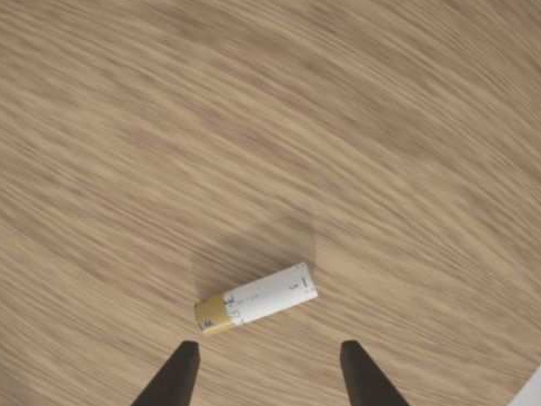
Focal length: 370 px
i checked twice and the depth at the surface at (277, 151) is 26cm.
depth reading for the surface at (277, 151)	26cm
